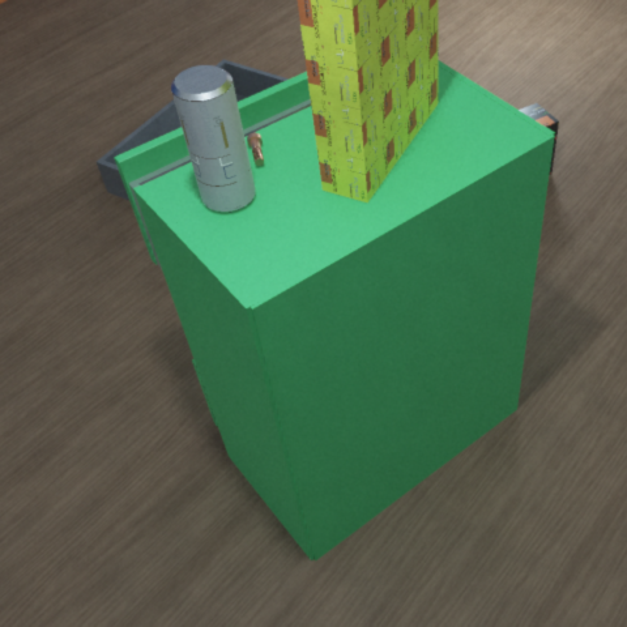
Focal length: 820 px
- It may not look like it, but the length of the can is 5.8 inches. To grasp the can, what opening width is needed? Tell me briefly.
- 2.1 inches
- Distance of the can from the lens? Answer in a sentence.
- The camera is 30.6 inches from the can.
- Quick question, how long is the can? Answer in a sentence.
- It's 5.8 inches long.
